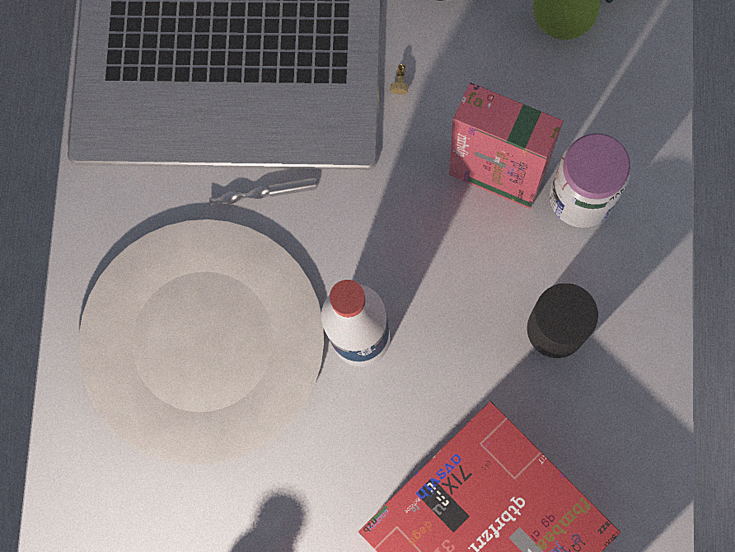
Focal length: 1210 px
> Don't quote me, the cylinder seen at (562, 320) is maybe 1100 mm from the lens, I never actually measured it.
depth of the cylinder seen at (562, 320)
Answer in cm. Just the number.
115.6
